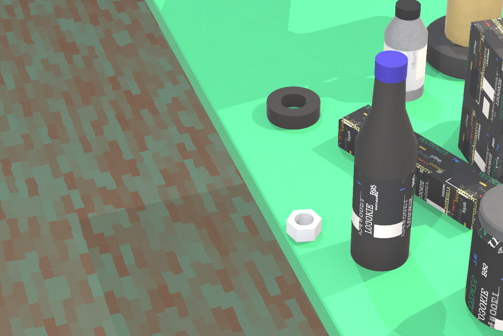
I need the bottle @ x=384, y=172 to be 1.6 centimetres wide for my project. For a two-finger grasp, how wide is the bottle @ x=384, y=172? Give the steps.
Distance ~ 111.2 cm
Edges: (354, 159), (416, 162)
Size in the image = sqrt((416 - 354)**2 + (162 - 159)**2) = 62 px
Focal length ~ 1170 px
True size = distance * size in the image / focal length = 111.2 * 62 / 1170 = 5.9 cm
